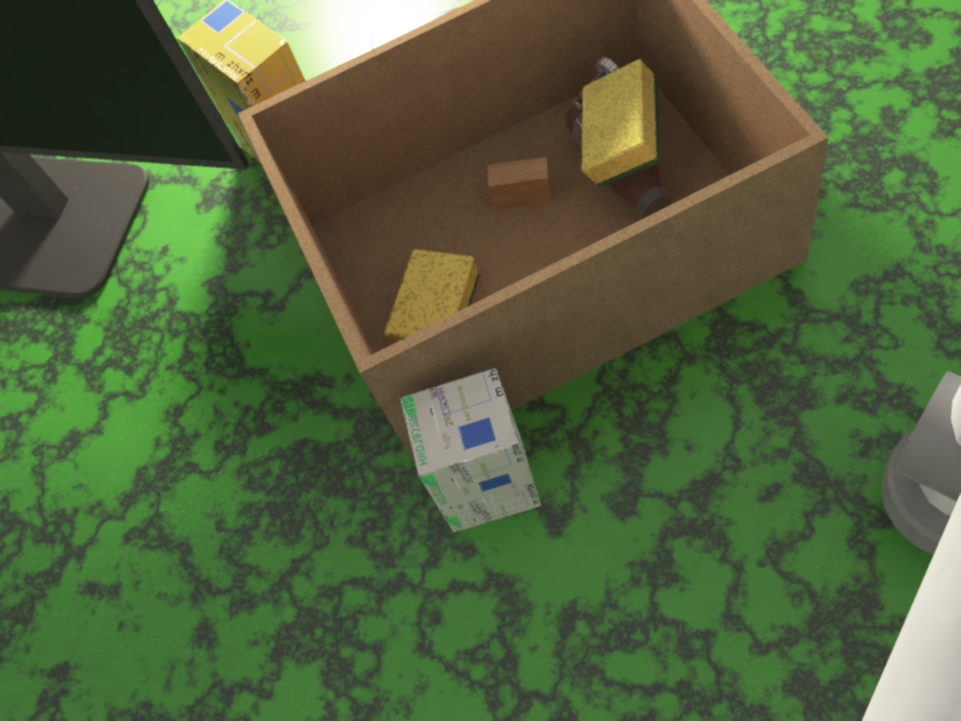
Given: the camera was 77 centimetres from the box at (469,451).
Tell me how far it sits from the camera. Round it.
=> 77 centimetres
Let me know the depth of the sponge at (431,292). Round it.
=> 96 centimetres
